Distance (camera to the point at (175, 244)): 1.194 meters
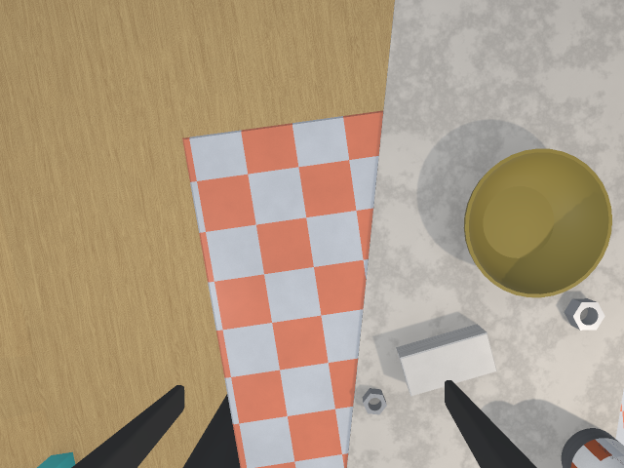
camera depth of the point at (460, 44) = 0.304 meters
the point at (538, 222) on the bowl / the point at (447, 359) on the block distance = 0.148 meters
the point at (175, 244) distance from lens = 1.194 meters
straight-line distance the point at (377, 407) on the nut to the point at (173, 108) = 1.106 meters
